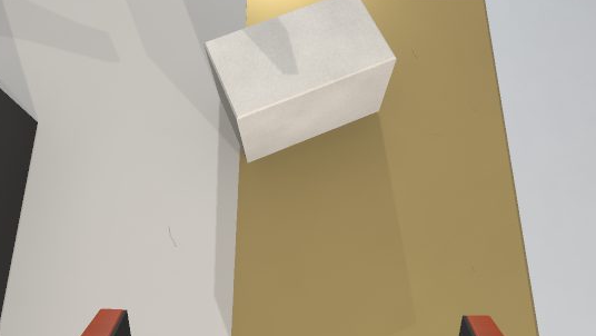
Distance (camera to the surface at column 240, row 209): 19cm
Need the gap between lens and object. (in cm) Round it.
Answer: 19cm
